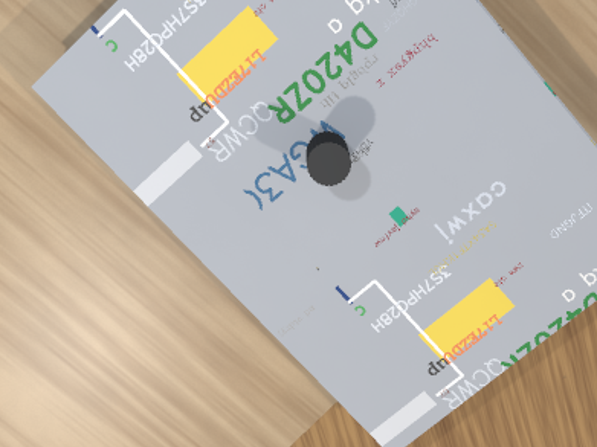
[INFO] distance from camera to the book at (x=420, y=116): 37.4 centimeters.
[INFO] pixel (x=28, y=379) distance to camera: 43.5 centimeters.
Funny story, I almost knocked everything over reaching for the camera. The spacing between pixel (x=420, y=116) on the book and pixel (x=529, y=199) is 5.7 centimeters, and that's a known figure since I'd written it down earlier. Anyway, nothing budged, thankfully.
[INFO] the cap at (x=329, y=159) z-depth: 35.1 centimeters.
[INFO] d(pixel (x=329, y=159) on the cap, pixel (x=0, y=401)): 20.8 centimeters.
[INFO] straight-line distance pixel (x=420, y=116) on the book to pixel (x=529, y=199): 5.7 centimeters.
